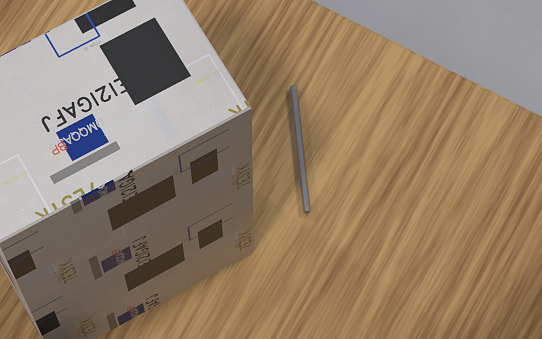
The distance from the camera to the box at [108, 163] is 23.1 inches.
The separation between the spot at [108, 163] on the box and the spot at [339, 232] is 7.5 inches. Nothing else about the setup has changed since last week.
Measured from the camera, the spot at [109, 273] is 26.1 inches away.
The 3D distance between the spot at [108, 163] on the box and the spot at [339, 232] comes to 7.5 inches.
